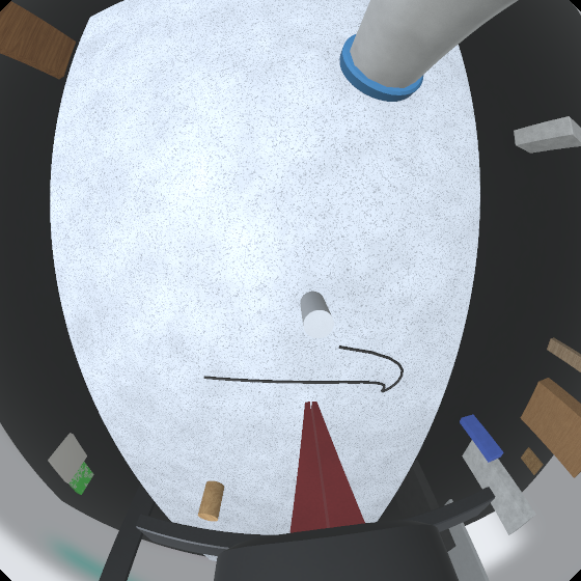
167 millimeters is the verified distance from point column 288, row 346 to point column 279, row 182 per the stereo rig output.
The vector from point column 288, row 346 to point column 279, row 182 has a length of 167 millimeters.
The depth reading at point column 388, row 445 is 316 millimeters.
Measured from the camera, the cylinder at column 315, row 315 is 197 millimeters away.
